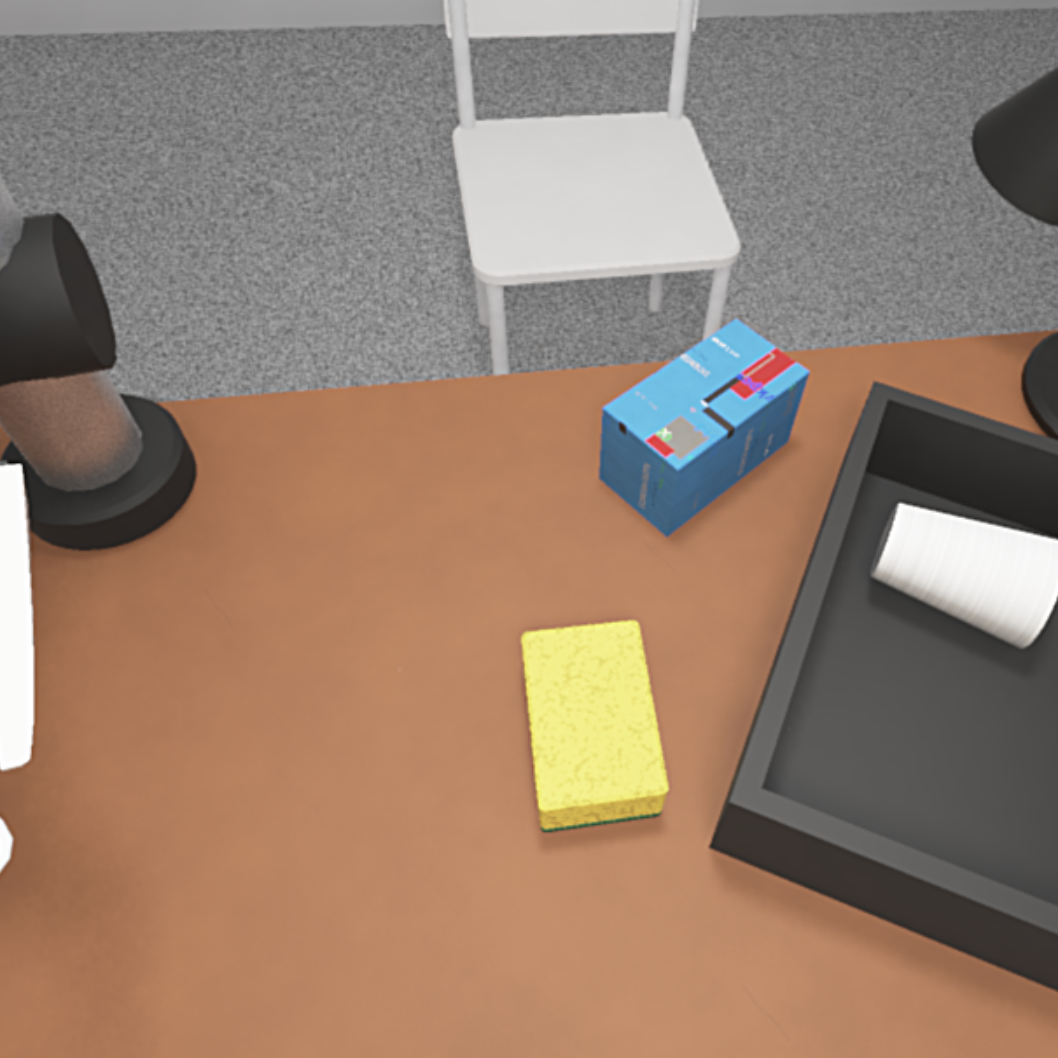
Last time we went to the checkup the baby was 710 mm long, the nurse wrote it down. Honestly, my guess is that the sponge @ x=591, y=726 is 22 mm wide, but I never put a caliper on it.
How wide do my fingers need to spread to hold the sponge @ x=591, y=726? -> That'd be about 65 mm.
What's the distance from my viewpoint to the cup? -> That's 534 mm.
